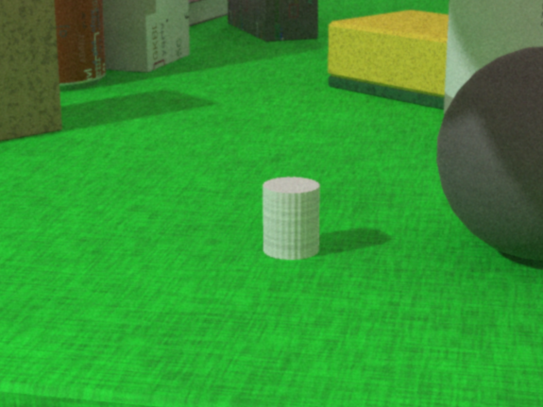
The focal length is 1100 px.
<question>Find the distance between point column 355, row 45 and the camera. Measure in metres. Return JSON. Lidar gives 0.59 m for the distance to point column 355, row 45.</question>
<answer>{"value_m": 0.59}</answer>
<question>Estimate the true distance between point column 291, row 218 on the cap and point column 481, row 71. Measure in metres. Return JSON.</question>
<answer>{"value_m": 0.07}</answer>
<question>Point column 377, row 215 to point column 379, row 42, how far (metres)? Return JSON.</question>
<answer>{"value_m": 0.2}</answer>
